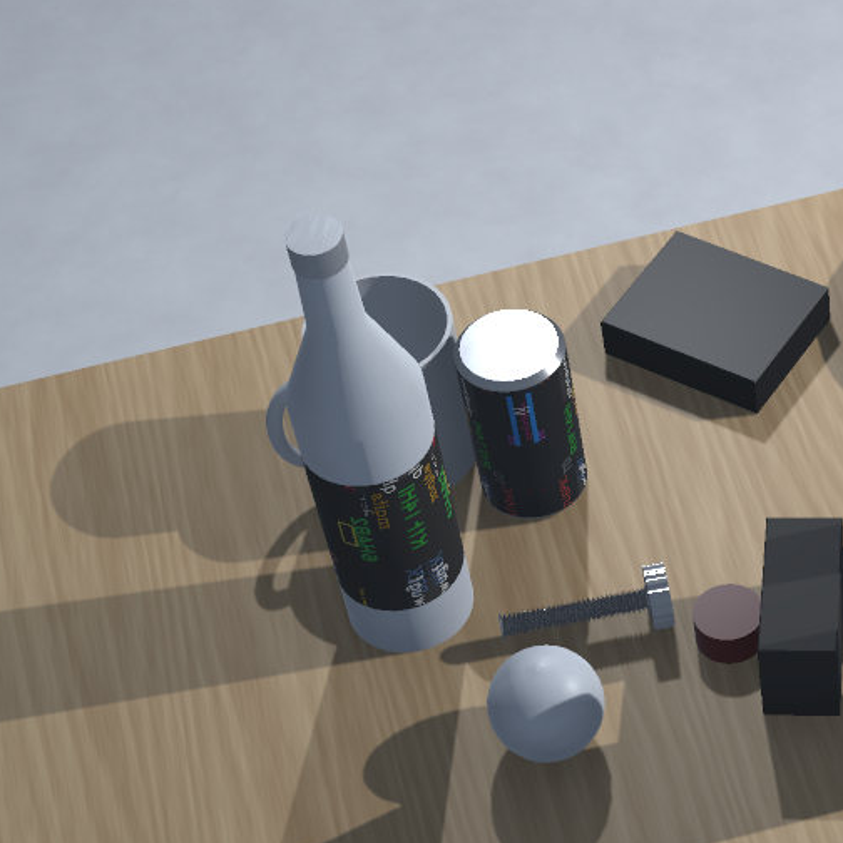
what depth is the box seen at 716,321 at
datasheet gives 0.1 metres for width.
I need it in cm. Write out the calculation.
True size = 10.0 cm, as given
Endpoints: (631, 286), (802, 354)
Apparent size = sqrt((802 - 631)^2 + (354 - 286)^2) = 184 px
Focal length ≈ 2610 px
Distance = focal length * true size / apparent size = 2610 * 10.0 / 184 = 141.8 cm
